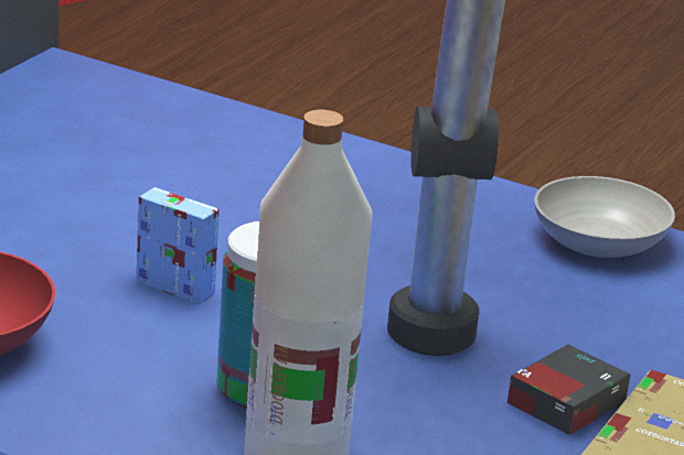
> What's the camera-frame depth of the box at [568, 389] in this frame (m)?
approximately 1.73 meters
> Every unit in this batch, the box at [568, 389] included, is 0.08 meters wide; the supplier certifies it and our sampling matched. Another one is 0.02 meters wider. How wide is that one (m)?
0.1 meters
